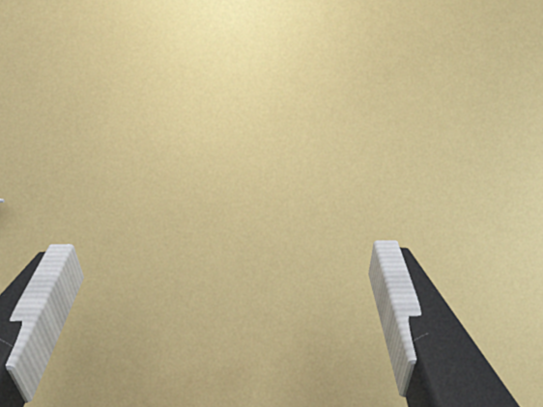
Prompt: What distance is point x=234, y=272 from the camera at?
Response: 14cm, roughly.

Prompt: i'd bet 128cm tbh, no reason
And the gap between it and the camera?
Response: Point x=234, y=272 sits about 14cm away.

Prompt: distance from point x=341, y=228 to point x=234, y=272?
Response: Estimated: 4cm.

